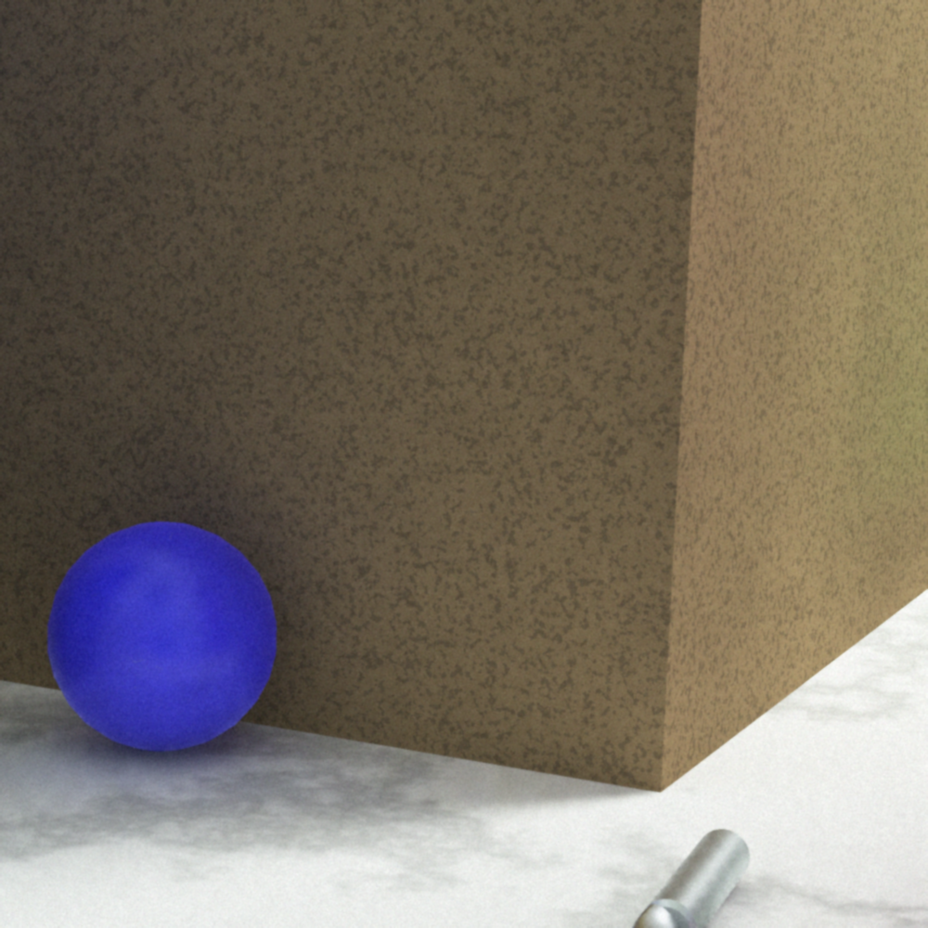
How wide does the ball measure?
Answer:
About 4.2 cm.
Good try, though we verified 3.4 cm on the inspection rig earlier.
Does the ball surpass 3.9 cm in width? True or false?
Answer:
False.
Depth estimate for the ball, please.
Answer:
About 37.3 cm.
